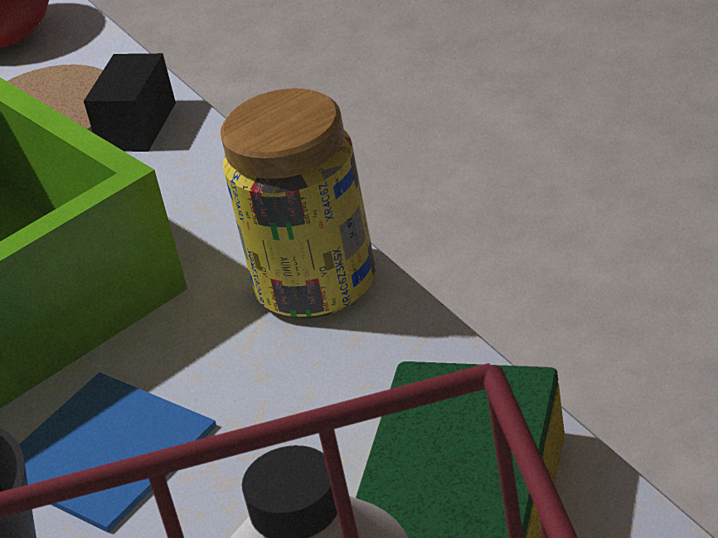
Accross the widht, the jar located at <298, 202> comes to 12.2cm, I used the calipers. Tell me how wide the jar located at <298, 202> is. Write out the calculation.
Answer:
True size = 12.2 cm (as stated)
So the width is 12.2 cm.
